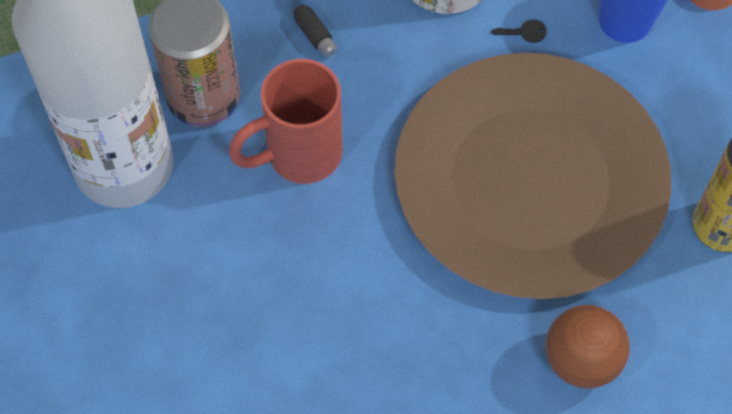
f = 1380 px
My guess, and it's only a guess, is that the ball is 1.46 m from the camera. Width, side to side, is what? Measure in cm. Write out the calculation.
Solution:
Depth ~ 108.3 cm
Edge pixels: (545, 346), (629, 346)
Span in the image = 629 - 545 = 84 px
Real span = depth * span in the image / focal length = 108.3 * 84 / 1380 = 6.6 cm
